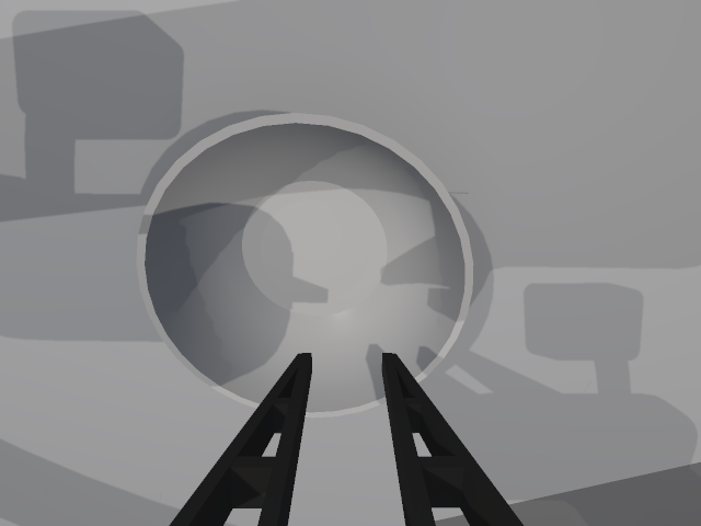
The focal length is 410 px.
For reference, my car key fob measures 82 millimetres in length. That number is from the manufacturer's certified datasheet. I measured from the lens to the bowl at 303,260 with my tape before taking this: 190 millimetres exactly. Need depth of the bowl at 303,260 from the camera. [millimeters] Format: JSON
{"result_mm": 190}
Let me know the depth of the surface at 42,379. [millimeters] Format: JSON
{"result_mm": 226}
